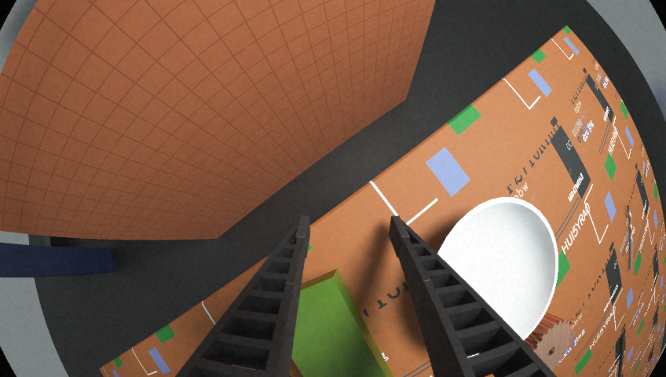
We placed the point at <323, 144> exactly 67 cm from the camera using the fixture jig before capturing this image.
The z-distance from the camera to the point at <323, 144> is 67 cm.
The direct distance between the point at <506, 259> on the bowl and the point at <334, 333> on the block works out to 11 cm.
